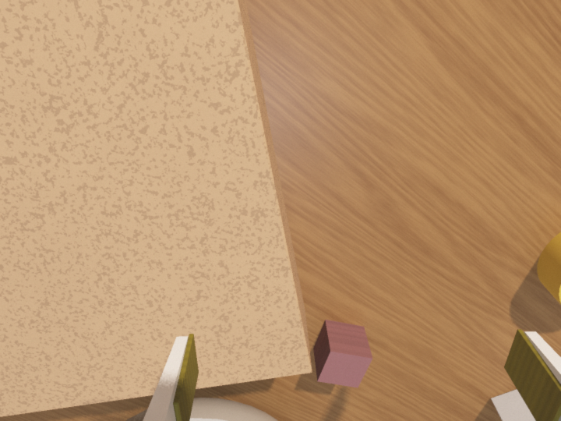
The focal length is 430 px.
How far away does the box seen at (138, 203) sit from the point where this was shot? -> about 148 millimetres
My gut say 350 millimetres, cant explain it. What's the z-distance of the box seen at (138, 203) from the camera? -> about 148 millimetres
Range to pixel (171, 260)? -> about 160 millimetres
